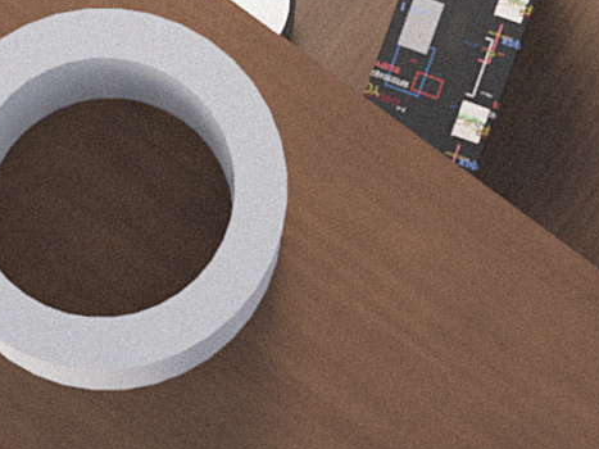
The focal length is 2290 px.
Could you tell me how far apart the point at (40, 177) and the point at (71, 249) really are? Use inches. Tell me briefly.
Just about 1 inch.

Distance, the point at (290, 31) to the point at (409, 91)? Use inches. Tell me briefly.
11 inches

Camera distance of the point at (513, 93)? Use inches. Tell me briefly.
48.3 inches from the camera.

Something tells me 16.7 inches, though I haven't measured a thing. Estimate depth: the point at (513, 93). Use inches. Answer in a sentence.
It's roughly 48.3 inches from the lens.

